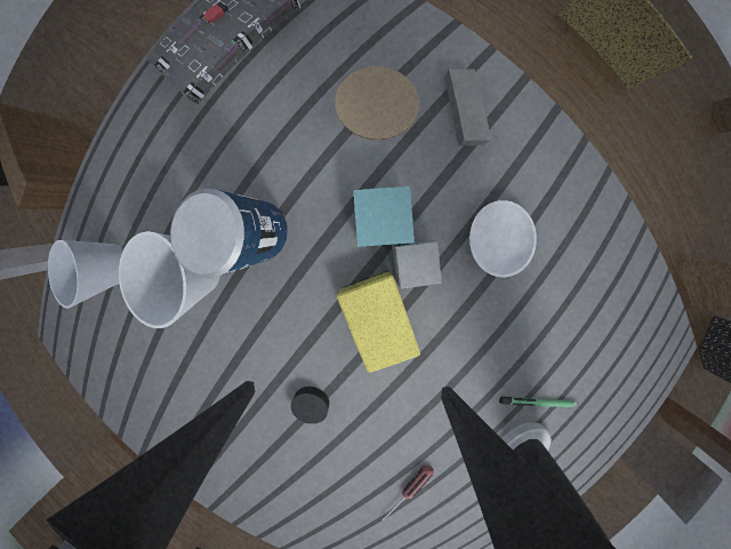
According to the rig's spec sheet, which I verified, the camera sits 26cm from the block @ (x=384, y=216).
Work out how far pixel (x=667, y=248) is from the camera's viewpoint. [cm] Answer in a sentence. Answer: The depth of pixel (x=667, y=248) is 116.8 centimeters.
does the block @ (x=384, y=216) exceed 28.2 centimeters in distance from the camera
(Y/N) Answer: N
